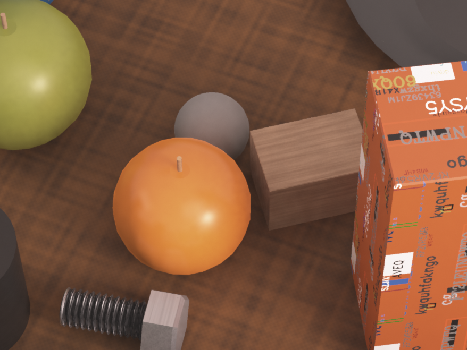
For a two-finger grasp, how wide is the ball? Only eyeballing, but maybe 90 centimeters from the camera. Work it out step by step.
Distance: about 88.5 cm
Edges: (181, 108), (249, 134)
Size in pixels = sqrt((249 - 181)^2 + (134 - 108)^2) = 73 px
Focal length: about 1690 px
Real size = distance * size in pixels / focal length = 88.5 * 73 / 1690 = 3.8 cm
